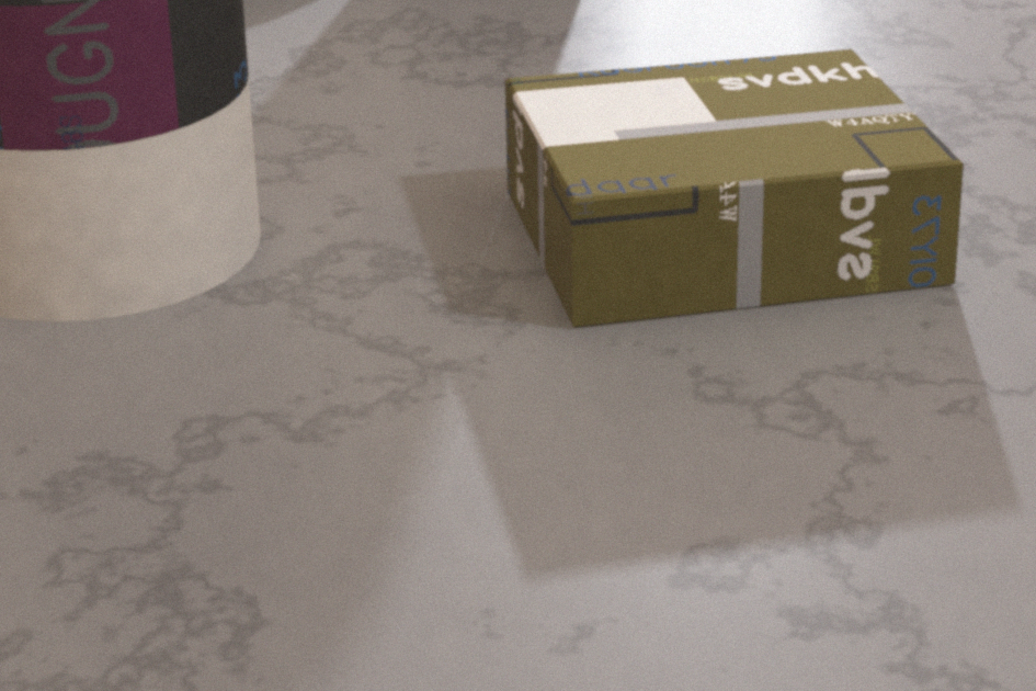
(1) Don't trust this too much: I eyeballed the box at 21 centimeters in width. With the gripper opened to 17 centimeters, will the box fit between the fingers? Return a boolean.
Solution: True
